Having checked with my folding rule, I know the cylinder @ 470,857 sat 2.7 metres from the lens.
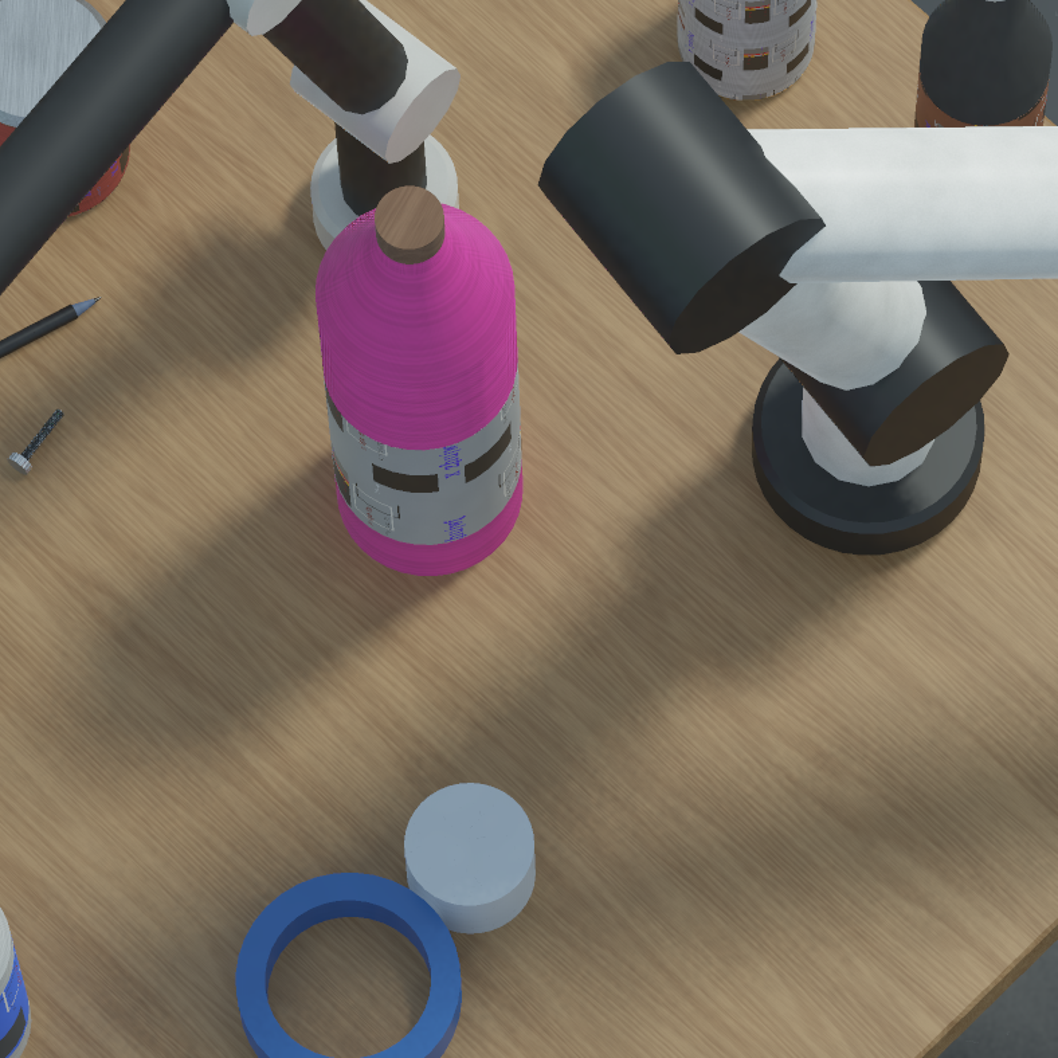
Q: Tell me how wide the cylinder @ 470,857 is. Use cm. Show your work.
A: Distance from the camera ≈ 270.0 cm (given)
Edge pixels: (406, 857), (533, 857)
Size in the image = 533 - 406 = 127 px
Focal length ≈ 6930 px
Physical size = distance from the camera * size in the image / focal length = 270.0 * 127 / 6930 = 4.9 cm
